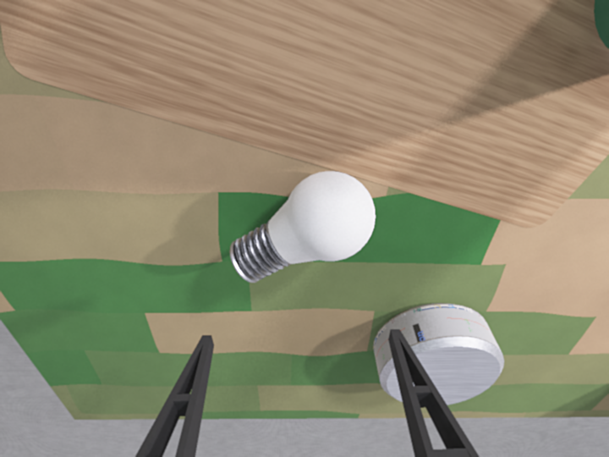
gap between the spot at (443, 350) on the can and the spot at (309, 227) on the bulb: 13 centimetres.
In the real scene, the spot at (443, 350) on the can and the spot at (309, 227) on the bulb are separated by 13 centimetres, point to point.
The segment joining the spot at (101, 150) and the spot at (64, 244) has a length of 7 centimetres.
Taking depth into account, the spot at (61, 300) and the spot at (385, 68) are 24 centimetres apart.
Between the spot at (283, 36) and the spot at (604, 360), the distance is 34 centimetres.
